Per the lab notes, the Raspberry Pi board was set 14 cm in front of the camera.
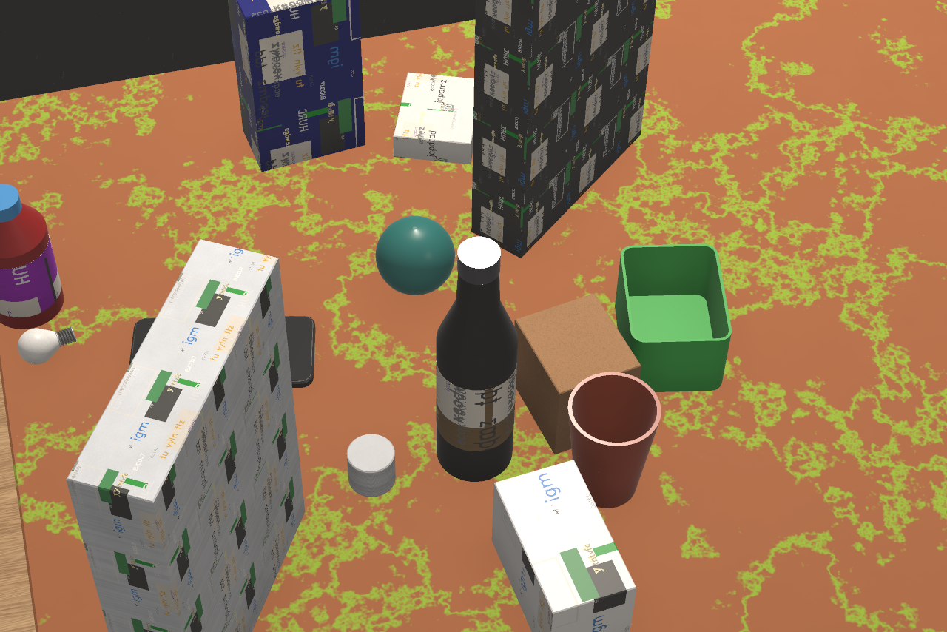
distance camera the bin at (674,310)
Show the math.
True size ≈ 9.2 cm
Edges: (616, 319), (729, 316)
Apparent size = √((729 − 616)² + (319 − 316)²) = 113 px
Focal length ≈ 1770 px
Depth = focal length × true size / apparent size = 1770 × 9.2 / 113 = 144.1 cm
